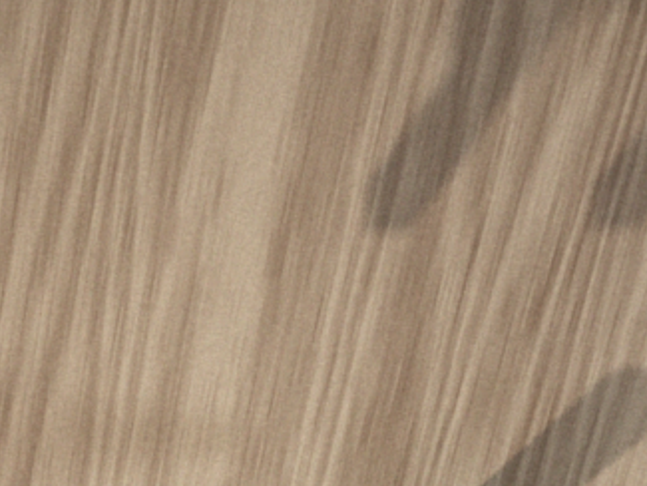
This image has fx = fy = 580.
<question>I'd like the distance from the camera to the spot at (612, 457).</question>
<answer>Approximately 9.8 in.</answer>
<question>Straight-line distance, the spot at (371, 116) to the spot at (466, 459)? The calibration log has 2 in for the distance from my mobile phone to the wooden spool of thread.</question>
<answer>Approximately 5.7 in.</answer>
